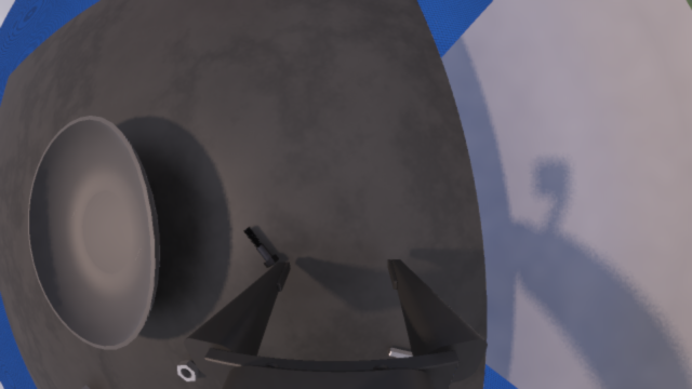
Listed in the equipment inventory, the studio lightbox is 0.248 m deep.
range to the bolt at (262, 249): 0.154 m
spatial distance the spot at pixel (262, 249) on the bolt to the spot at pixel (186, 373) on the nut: 0.135 m
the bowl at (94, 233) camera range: 0.135 m
